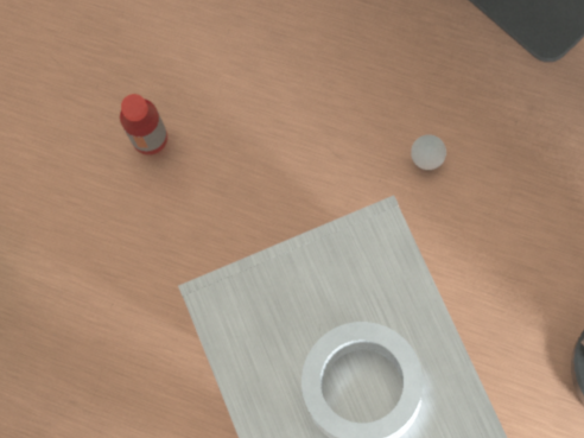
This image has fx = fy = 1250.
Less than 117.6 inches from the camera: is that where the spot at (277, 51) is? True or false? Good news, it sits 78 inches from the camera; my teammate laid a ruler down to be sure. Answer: True
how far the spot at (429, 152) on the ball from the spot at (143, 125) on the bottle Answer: Approximately 16.8 inches
